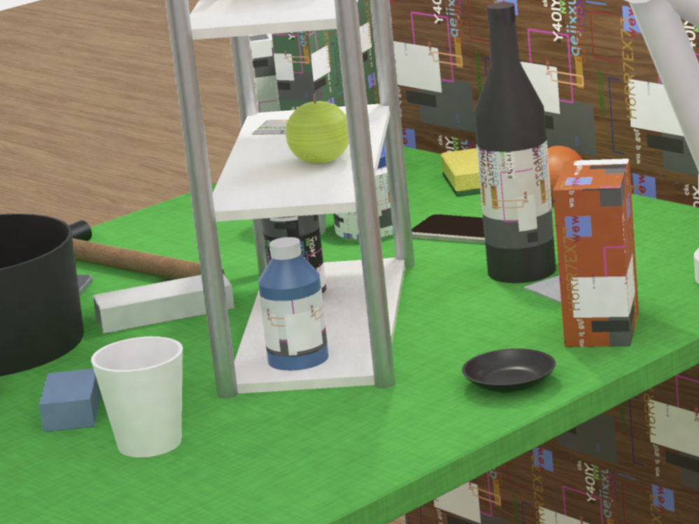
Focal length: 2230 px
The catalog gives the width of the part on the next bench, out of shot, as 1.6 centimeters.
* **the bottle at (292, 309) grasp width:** 6 centimeters
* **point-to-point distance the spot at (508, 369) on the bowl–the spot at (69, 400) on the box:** 43 centimeters
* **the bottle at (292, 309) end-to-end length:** 13 centimeters
